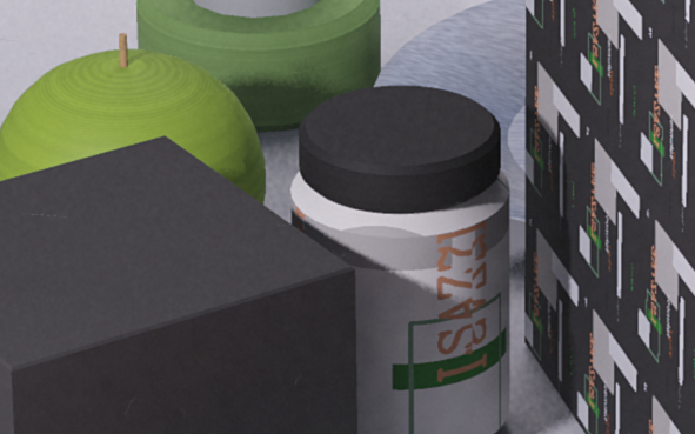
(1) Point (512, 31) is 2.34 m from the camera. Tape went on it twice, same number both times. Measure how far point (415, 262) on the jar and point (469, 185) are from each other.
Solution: 0.04 m.
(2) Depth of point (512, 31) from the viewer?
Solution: 2.34 m.
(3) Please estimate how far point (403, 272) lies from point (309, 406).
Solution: 0.07 m.
